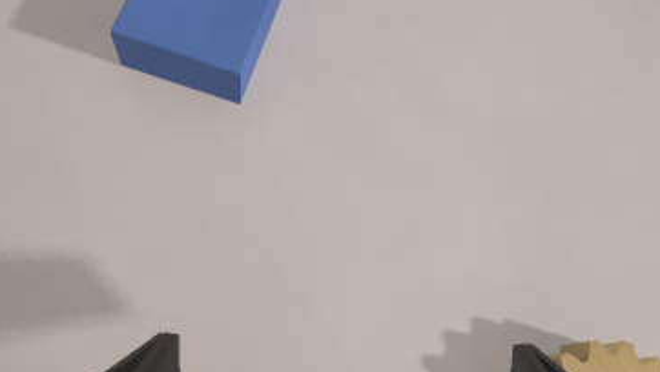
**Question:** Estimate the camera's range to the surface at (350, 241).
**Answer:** About 203 millimeters.

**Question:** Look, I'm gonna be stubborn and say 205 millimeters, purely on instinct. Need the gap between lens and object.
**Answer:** About 203 millimeters.

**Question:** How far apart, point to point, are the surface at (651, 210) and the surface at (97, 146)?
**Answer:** About 195 millimeters.

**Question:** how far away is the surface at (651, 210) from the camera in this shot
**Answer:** About 222 millimeters.

